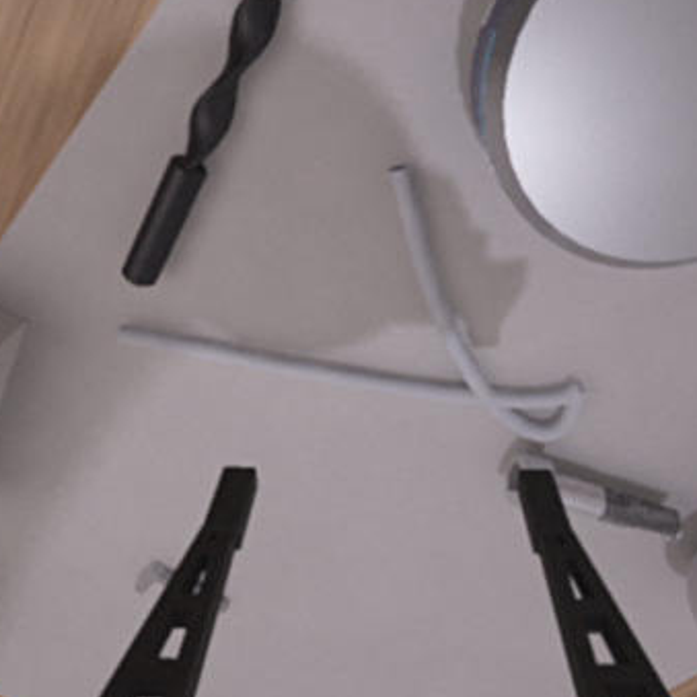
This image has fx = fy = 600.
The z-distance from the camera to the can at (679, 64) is 11 cm.
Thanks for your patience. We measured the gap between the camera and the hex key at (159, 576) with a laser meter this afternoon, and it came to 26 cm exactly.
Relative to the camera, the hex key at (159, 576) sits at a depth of 26 cm.
